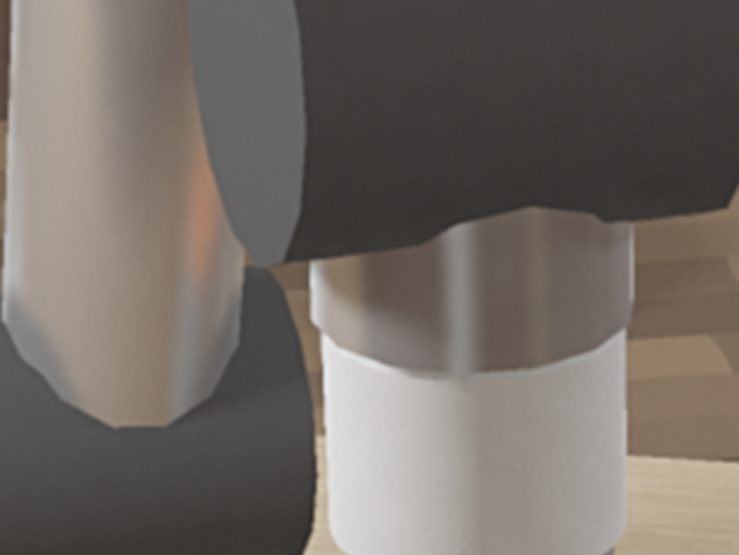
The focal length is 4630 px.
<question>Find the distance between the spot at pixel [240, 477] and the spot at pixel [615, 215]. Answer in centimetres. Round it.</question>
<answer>My estimate is 42 centimetres.</answer>
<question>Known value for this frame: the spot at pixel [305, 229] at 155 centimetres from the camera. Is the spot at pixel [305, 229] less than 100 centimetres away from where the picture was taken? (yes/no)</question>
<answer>no</answer>
